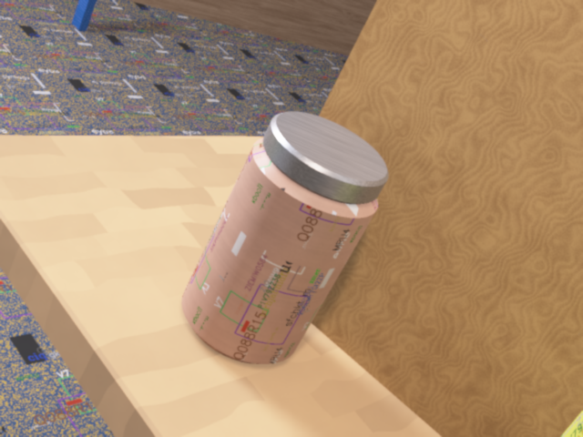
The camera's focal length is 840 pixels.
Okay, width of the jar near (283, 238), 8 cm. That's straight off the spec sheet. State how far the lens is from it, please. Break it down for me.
Actual size ~ 8.0 cm, as given
Endpoints: (222, 211), (340, 270)
Apparent size = sqrt((340 - 222)**2 + (270 - 211)**2) = 132 px
Depth = focal length * actual size / apparent size = 840 * 8.0 / 132 = 50.9 cm
